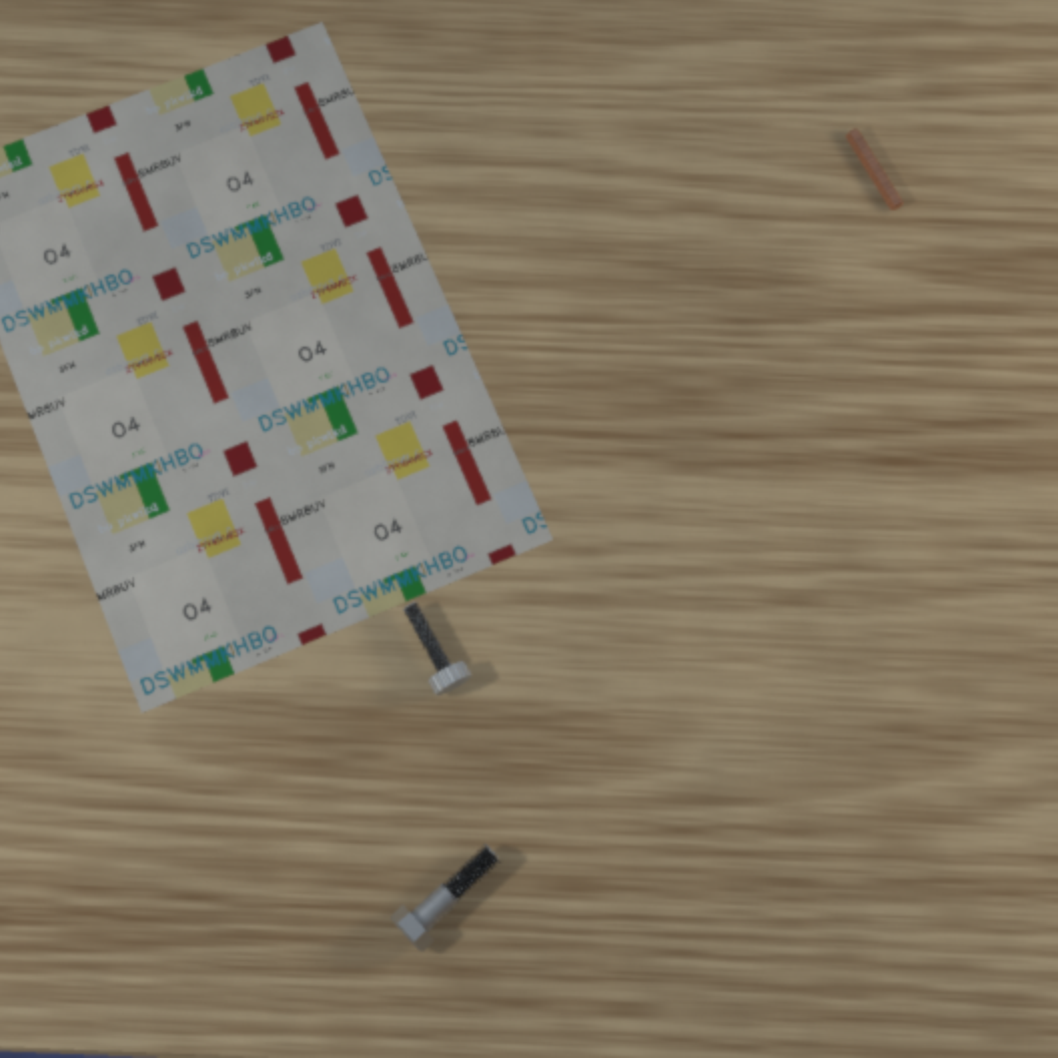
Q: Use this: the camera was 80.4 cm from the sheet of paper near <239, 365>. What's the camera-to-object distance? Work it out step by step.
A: Depth = 80.4 cm, as given
There's nothing to calculate: the depth is 80.4 cm.
